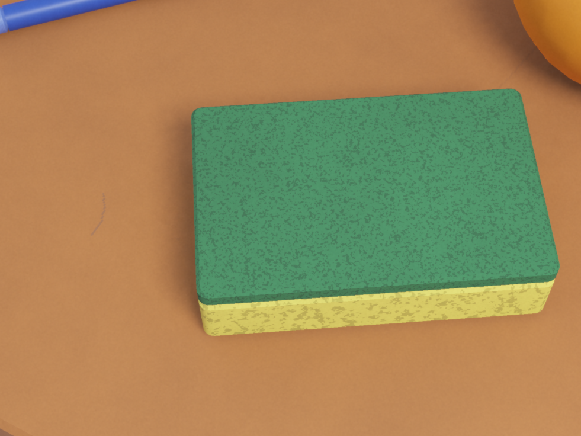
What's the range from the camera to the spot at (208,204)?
About 300 millimetres
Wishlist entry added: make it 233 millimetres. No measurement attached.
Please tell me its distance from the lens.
About 300 millimetres
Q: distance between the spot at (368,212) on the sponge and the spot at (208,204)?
About 44 millimetres
